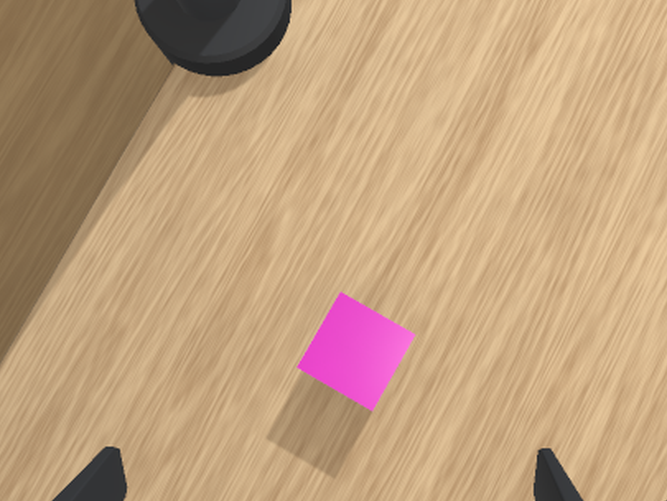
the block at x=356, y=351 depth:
0.29 m
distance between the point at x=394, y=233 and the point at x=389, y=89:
0.09 m
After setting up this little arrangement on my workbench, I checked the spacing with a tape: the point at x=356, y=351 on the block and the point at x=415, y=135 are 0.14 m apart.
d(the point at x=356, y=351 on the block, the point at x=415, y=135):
0.14 m
